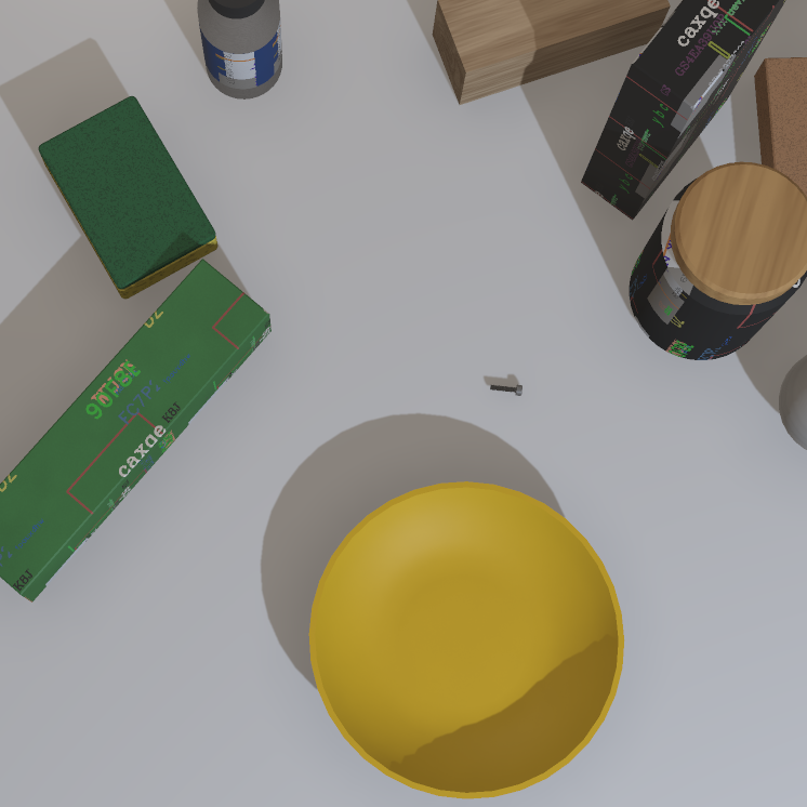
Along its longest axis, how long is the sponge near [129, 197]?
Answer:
That's around 3.8 in.
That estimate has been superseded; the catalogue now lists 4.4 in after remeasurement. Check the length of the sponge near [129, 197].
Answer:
No need to estimate: it's 4.4 in.
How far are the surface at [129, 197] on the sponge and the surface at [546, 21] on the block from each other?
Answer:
Straight line: 11 in.
